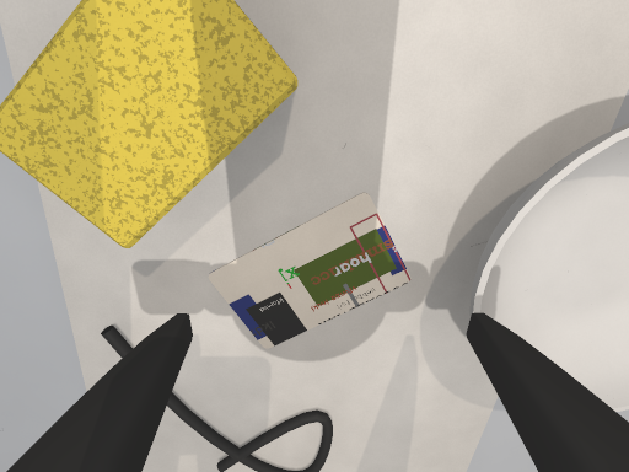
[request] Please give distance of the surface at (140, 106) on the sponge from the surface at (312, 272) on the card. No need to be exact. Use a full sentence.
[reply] The direct distance between the surface at (140, 106) on the sponge and the surface at (312, 272) on the card works out to 10 cm.
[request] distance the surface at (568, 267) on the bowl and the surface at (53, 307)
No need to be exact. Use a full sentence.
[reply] Taking depth into account, the surface at (568, 267) on the bowl and the surface at (53, 307) are 26 cm apart.
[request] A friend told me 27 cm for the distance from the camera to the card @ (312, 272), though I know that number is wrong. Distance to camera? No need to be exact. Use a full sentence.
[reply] The range from the camera to the card @ (312, 272) is 17 cm.
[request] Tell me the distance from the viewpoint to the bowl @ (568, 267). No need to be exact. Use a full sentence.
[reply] The bowl @ (568, 267) sits 18 cm from the camera.
